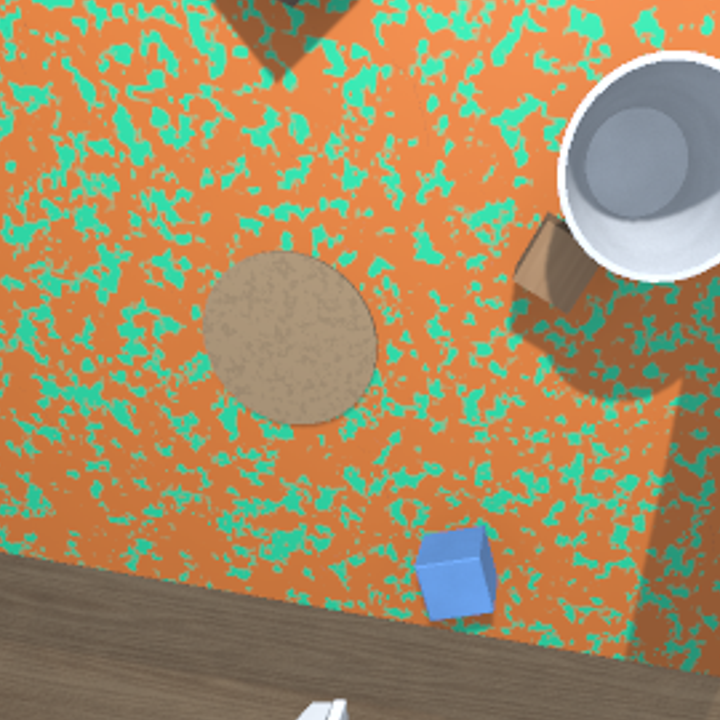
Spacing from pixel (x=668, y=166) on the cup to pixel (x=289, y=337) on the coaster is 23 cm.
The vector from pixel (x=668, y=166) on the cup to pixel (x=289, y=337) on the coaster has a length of 23 cm.
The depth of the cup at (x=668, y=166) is 37.3 cm.
